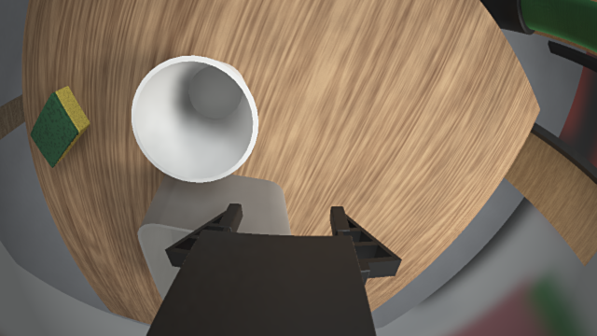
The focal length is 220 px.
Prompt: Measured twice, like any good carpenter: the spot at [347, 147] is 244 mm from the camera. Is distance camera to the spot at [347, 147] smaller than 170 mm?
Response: no

